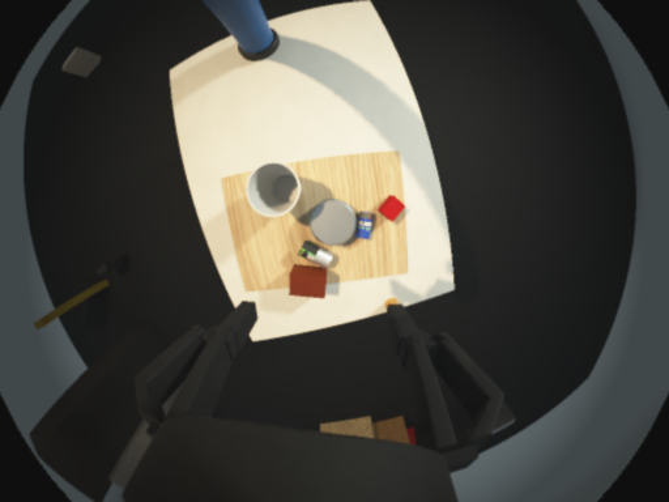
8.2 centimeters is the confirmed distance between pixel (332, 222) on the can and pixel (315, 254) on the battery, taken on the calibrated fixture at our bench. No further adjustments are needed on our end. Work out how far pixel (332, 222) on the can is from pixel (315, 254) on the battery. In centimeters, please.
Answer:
I get 8.2 centimeters.
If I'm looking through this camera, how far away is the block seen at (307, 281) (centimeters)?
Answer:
Depth: 50.4 centimeters.
